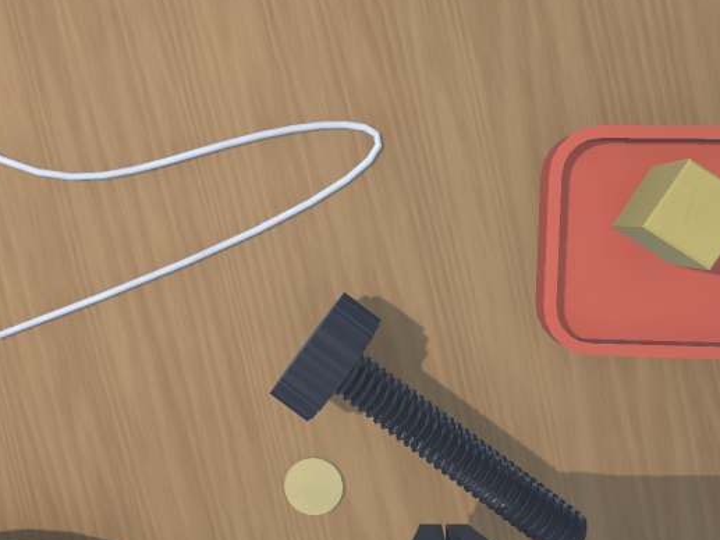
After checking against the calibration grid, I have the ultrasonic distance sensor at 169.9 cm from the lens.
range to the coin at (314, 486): 24.2 cm
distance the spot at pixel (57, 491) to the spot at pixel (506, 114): 25.7 cm
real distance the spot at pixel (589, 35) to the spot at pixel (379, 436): 18.9 cm
